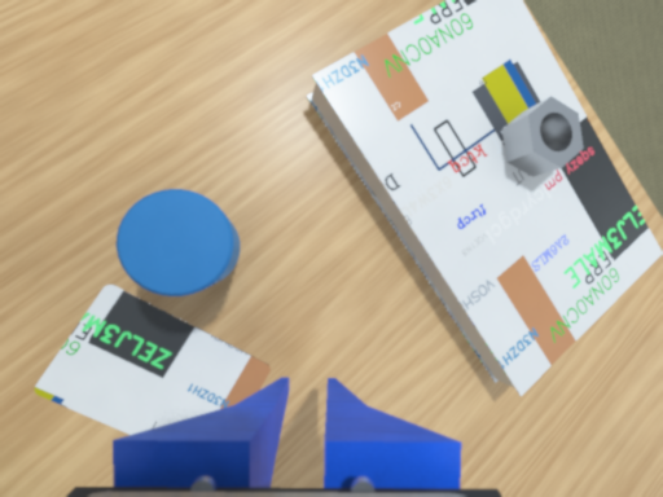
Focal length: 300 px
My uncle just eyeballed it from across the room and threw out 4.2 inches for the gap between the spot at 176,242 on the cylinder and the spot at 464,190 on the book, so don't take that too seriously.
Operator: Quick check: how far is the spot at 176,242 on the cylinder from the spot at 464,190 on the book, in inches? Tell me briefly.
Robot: Close to 5.4 inches.
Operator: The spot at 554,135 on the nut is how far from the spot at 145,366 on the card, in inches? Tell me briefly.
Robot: Around 9.4 inches, point to point.
